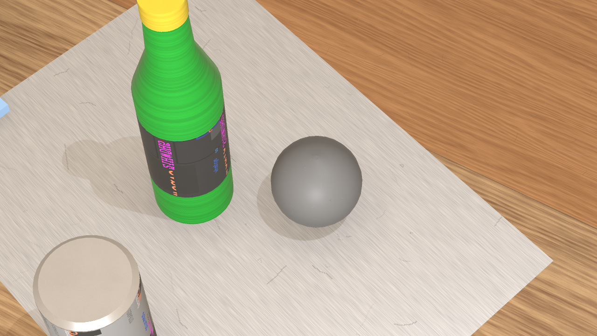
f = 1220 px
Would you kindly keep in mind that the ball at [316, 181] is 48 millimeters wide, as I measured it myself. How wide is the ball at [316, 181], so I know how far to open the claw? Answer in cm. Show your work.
Real size ≈ 4.8 cm (from the question)
Answer: 4.8 cm
